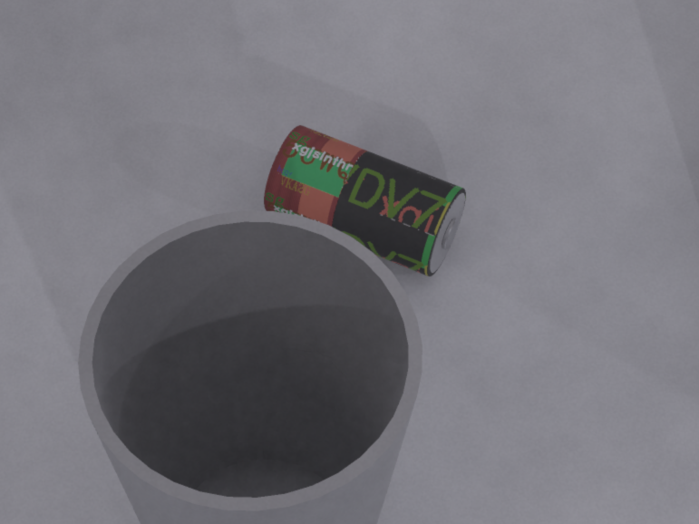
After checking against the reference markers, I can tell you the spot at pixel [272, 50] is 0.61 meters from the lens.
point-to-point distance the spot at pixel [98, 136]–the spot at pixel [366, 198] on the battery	0.09 meters
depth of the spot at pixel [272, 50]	0.61 meters
